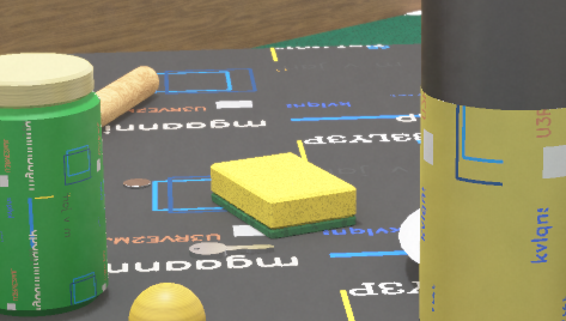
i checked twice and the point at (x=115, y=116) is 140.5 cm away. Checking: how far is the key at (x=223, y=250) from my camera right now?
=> ~110.2 cm
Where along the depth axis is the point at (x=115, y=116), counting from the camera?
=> 140.5 cm
